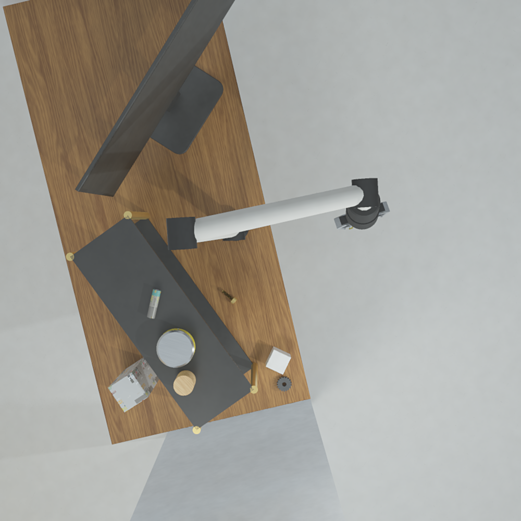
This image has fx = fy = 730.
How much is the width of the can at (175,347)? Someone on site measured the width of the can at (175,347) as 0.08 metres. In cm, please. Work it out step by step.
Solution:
Real span ≈ 8.0 cm (your figure)
No estimate is needed, so the answer is 8.0 cm.
